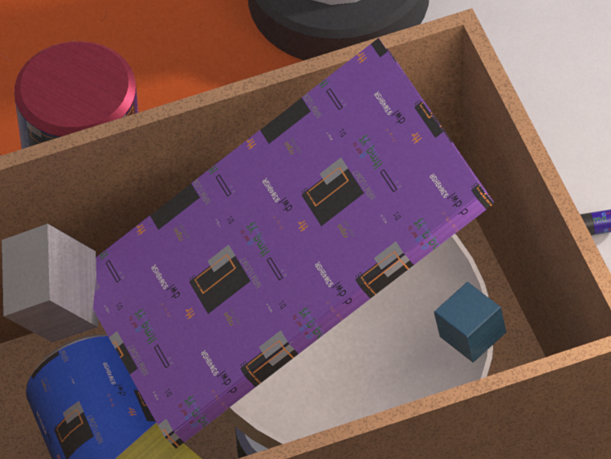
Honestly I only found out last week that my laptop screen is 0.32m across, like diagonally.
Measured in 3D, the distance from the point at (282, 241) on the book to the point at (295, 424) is 0.14m.
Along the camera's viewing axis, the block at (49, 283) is 2.55m out.
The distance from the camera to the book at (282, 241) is 2.53m.
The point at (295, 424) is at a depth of 2.63m.
